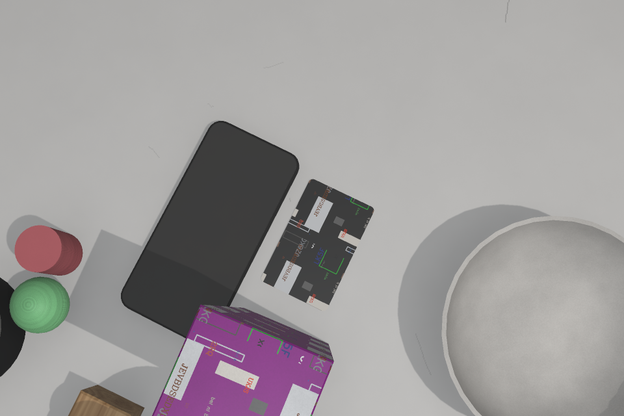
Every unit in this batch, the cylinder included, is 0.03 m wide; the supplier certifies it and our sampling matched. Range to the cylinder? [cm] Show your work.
Physical size ~ 3.0 cm (given)
Endpoints: (45, 273), (51, 228)
Apparent size = sqrt((51 - 45)**2 + (273 - 228)**2) = 45 px
Focal length ~ 680 px
Distance from the camera = focal length * physical size / apparent size = 680 * 3.0 / 45 = 45.3 cm
